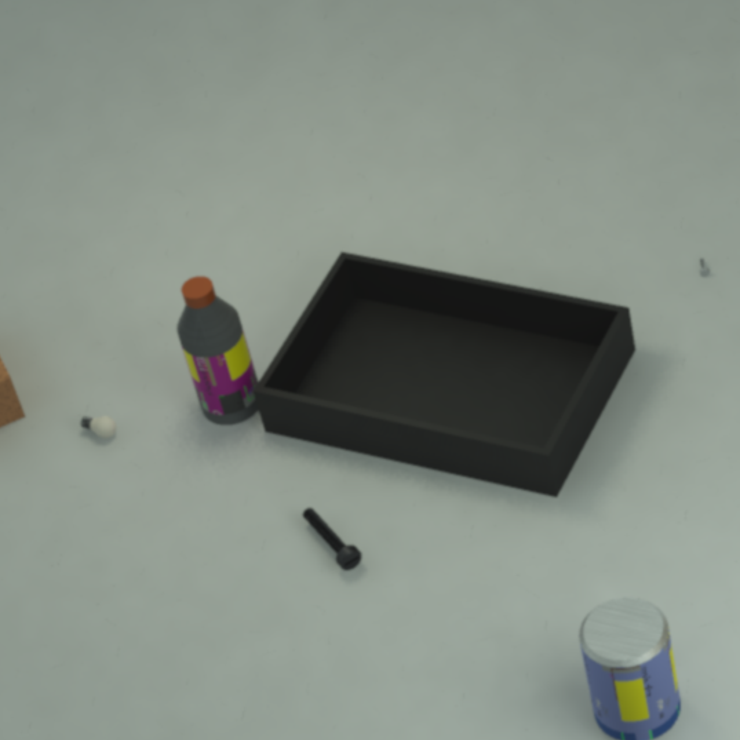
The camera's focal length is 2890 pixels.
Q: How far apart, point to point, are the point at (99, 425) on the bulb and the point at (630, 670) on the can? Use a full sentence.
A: From the point at (99, 425) on the bulb to the point at (630, 670) on the can it is 2.2 ft.
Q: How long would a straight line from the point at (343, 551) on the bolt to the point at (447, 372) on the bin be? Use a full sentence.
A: Measured point to point, the point at (343, 551) on the bolt and the point at (447, 372) on the bin are 0.8 ft apart.
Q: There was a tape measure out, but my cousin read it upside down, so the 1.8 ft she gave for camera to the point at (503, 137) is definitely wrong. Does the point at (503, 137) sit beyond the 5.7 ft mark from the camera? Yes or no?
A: yes
